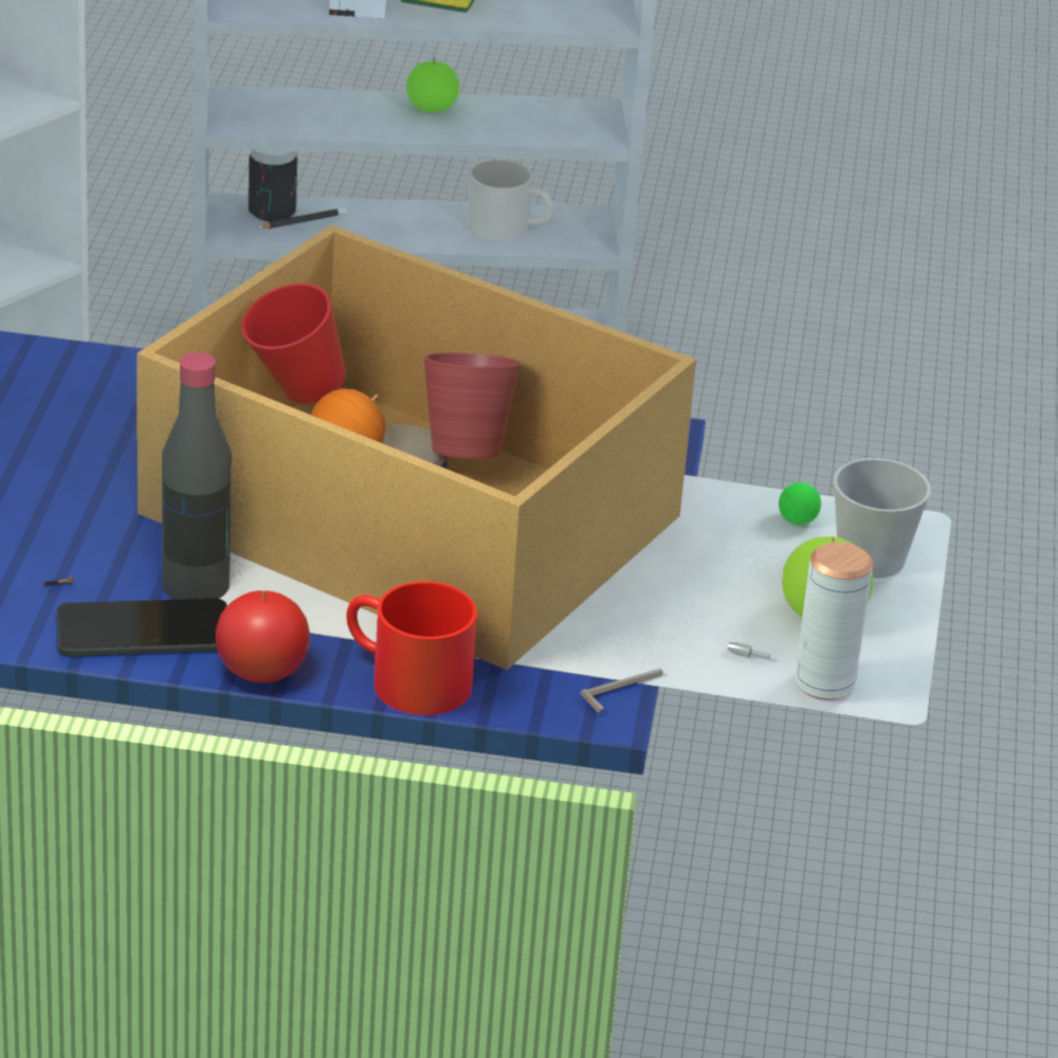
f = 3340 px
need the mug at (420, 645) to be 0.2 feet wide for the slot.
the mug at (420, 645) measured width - 0.3 feet
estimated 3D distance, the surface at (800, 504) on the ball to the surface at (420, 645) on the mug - 1.5 feet
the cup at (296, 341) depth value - 10.2 feet
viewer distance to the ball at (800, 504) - 10.1 feet
